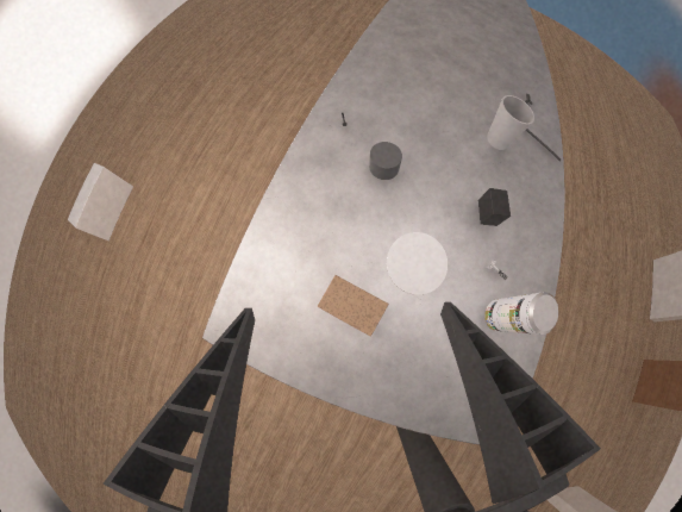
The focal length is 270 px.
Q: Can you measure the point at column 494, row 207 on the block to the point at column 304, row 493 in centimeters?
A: 164.8 cm
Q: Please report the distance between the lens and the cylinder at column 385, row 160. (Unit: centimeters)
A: 40.9 cm
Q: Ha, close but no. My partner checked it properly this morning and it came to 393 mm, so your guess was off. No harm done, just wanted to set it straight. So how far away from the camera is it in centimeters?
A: 39.3 cm
